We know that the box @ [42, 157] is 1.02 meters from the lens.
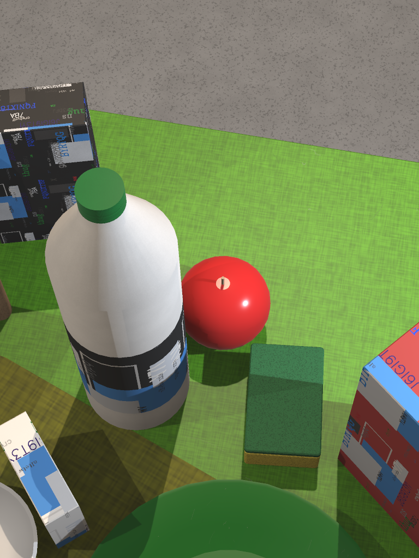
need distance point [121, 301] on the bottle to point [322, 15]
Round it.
1.87 meters
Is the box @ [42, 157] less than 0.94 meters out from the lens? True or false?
False
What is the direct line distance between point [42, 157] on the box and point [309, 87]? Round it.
1.53 meters
